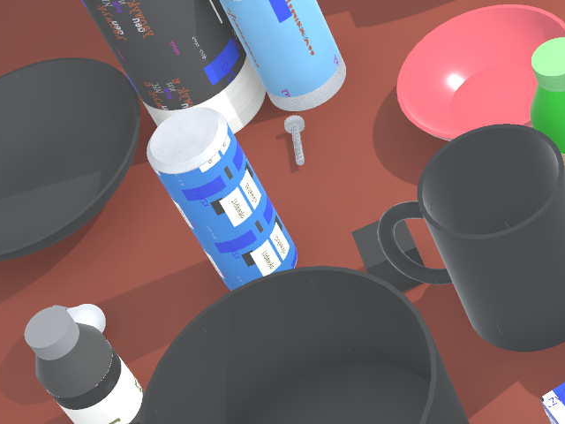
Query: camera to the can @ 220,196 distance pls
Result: Measured from the camera, the can @ 220,196 is 91.3 cm away.
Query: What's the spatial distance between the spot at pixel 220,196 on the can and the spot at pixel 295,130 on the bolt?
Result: The vector from the spot at pixel 220,196 on the can to the spot at pixel 295,130 on the bolt has a length of 16.4 cm.
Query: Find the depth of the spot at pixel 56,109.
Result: The spot at pixel 56,109 has a depth from the camera of 116.4 cm.
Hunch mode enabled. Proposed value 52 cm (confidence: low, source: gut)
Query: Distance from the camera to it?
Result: The camera is separated from the spot at pixel 56,109 by 116.4 cm.
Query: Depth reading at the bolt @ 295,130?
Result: Along the camera's viewing axis, the bolt @ 295,130 is 106.3 cm out.
